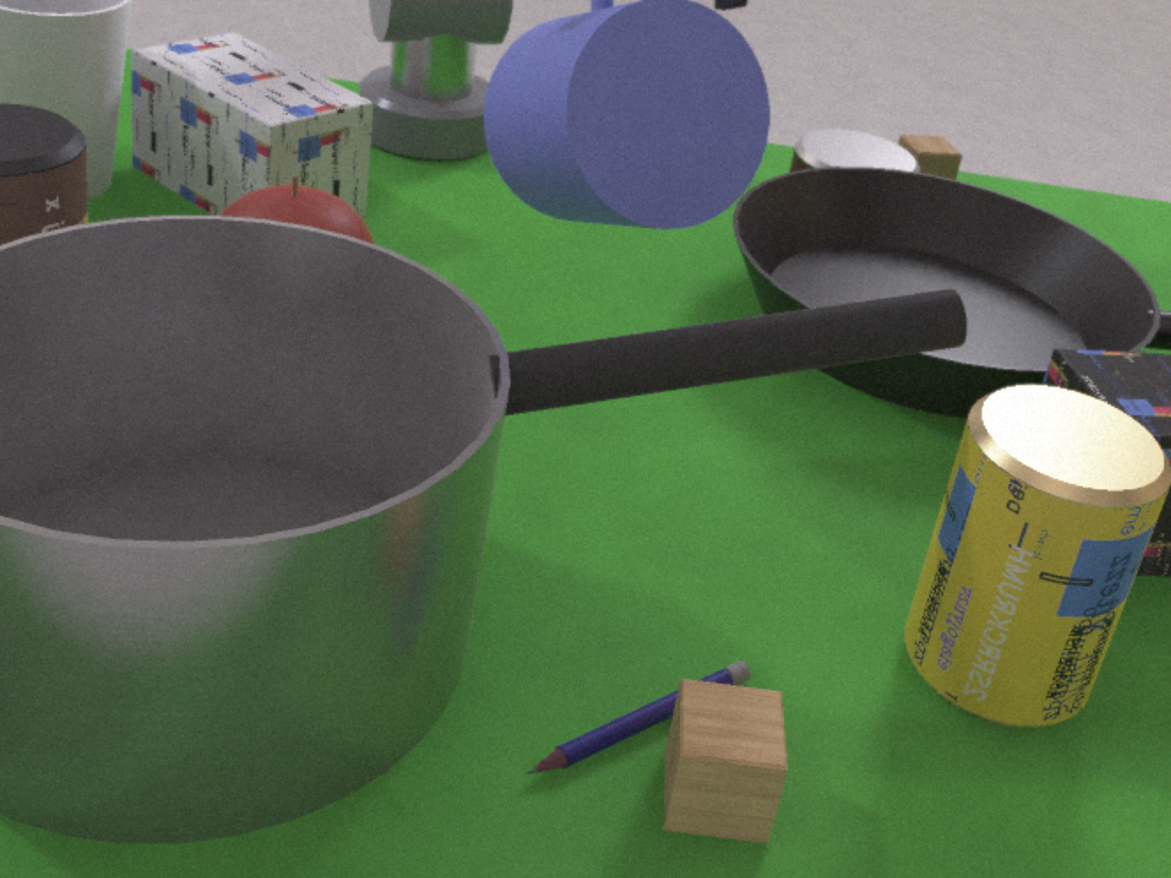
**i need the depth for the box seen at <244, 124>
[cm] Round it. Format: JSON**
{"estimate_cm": 75}

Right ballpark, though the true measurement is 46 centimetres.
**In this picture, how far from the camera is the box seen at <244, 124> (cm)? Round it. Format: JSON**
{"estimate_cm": 46}

